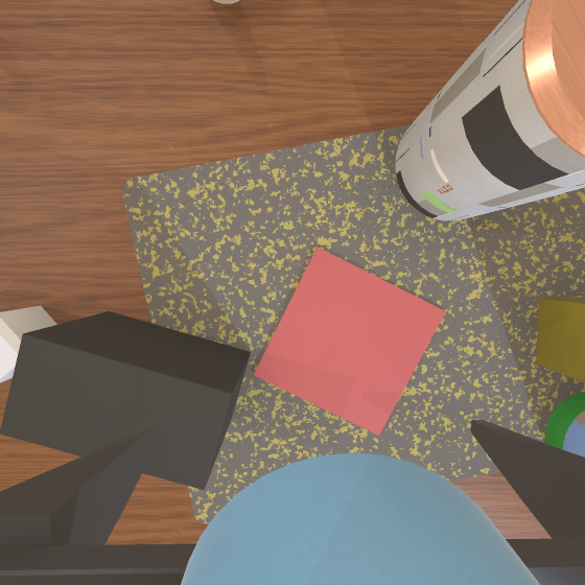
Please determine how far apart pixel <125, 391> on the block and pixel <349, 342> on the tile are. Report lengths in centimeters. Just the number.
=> 12.6
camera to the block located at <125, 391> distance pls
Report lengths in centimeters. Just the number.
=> 14.7
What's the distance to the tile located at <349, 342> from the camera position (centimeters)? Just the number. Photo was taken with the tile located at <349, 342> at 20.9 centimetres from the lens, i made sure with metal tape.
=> 20.9
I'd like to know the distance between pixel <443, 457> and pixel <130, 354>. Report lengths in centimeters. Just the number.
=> 19.4
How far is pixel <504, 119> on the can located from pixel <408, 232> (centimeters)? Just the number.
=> 10.5
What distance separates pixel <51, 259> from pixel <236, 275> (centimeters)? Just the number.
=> 11.1
